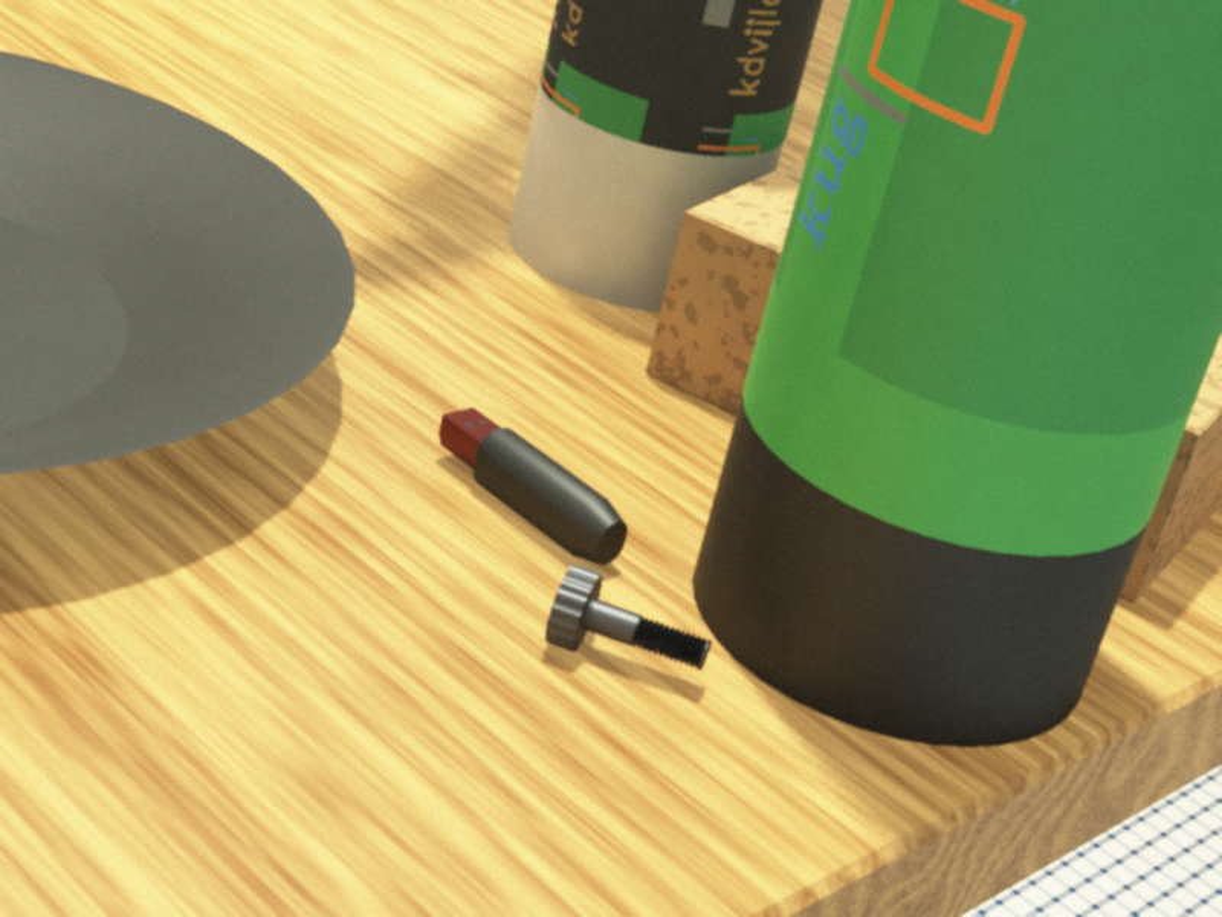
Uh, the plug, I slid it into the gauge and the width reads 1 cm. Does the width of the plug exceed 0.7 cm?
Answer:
Yes.
